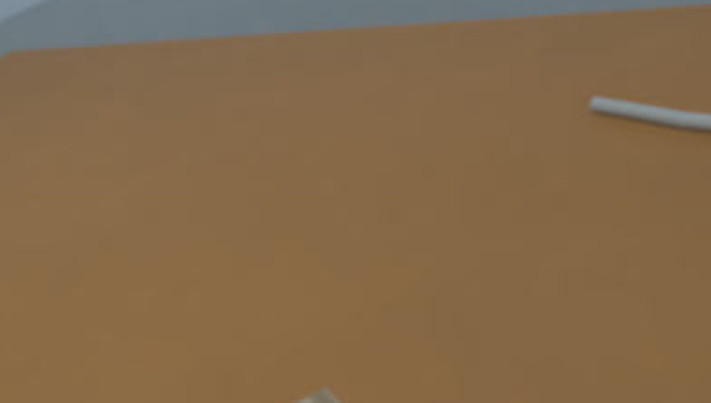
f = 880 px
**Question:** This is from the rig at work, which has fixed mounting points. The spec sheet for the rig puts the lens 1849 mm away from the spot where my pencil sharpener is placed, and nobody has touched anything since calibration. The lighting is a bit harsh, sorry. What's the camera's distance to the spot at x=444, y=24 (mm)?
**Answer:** 567 mm

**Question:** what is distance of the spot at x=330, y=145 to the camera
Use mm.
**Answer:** 435 mm

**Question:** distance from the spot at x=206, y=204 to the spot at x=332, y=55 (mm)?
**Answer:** 192 mm

